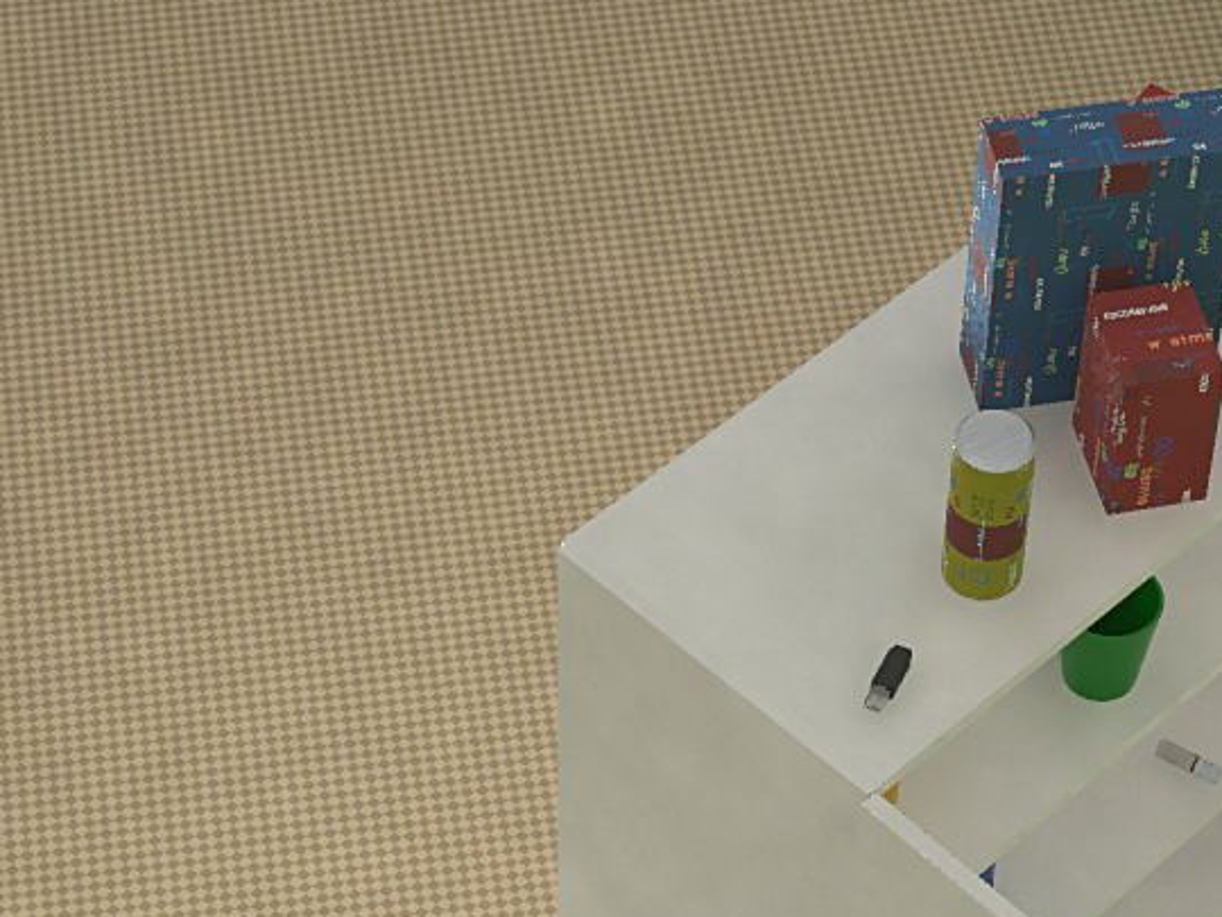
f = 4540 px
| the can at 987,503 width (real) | 0.05 m |
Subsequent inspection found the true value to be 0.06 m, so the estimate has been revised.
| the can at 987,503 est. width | 0.06 m |
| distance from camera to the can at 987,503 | 3.43 m |
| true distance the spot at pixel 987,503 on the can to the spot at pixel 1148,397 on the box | 0.16 m |
